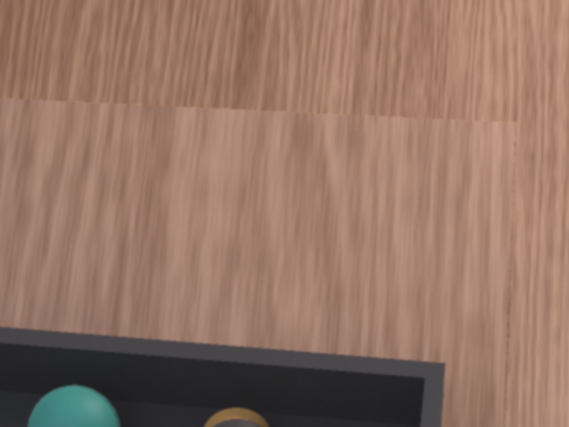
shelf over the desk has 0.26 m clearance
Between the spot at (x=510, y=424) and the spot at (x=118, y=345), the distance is 0.82 m.
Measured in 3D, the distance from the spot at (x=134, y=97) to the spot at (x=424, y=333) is 0.94 m.
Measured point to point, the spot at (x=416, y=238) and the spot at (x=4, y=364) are 0.35 m apart.
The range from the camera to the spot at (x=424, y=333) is 2.23 m.
